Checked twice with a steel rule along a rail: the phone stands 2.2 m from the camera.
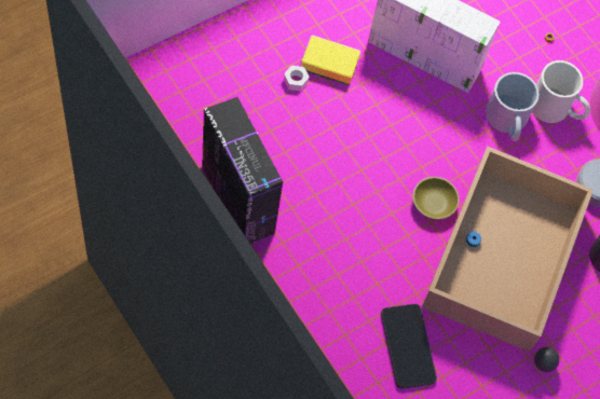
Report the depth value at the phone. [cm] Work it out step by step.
Depth ≈ 220.0 cm (as stated)
No estimate is needed, so the answer is 220.0 cm.
